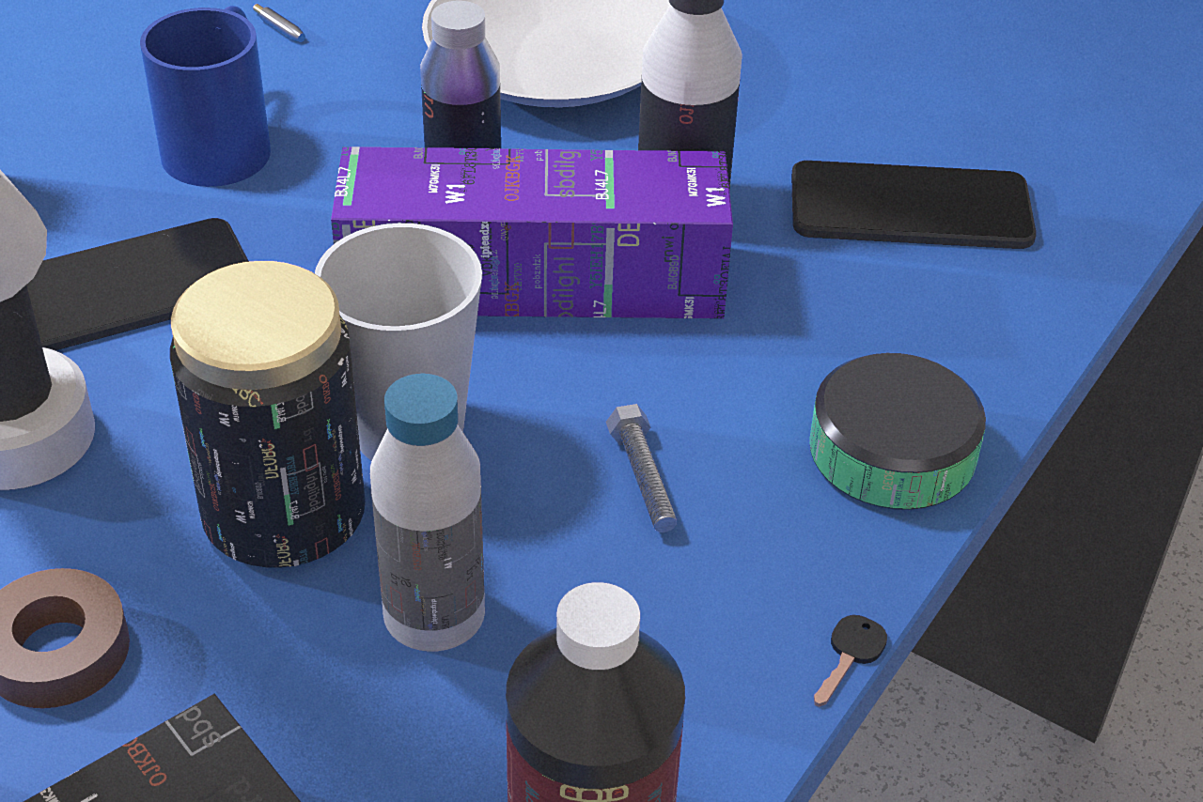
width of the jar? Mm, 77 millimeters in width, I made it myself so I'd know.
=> 77 millimeters.
